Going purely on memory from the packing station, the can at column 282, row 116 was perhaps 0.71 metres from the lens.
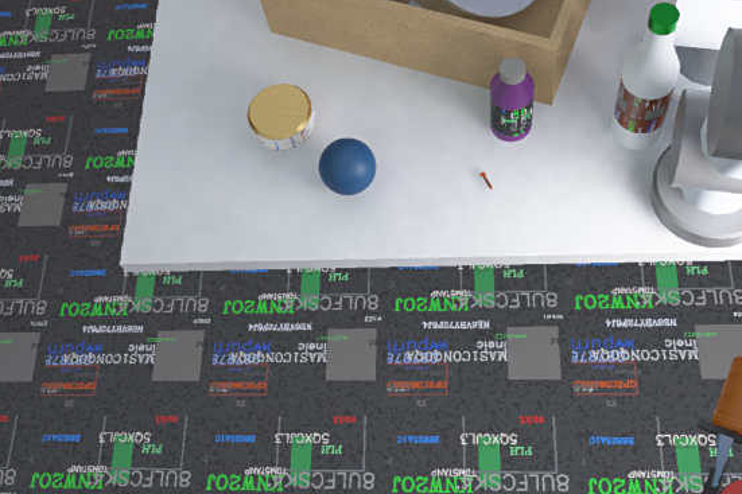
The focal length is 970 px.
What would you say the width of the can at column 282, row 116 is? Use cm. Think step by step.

Distance ~ 124.8 cm
Edges: (251, 126), (311, 106)
Span in the image = sqrt((311 - 251)**2 + (126 - 106)**2) = 63 px
Real span = distance * span in the image / focal length = 124.8 * 63 / 970 = 8.1 cm
